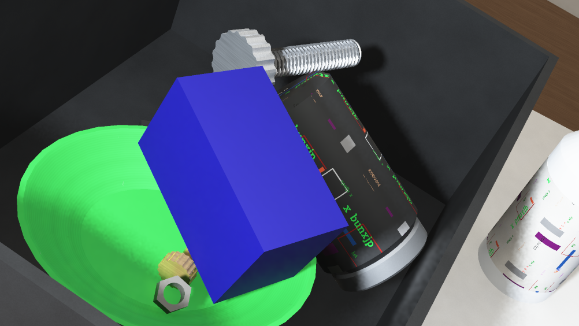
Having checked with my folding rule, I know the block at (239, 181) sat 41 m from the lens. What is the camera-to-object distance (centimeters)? Roughly 40.6 cm. The 41 m figure must have the wrong number or unit.
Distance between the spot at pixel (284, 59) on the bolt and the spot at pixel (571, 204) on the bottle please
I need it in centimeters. 23.4 cm
